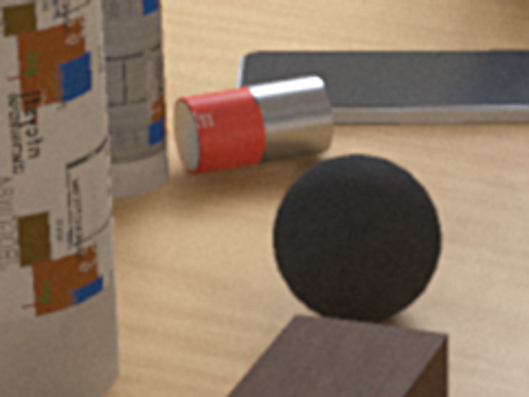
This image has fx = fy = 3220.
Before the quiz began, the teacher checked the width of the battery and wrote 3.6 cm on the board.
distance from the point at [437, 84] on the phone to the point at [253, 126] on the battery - 13.3 cm
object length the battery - 7.5 cm
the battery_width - 3.6 cm
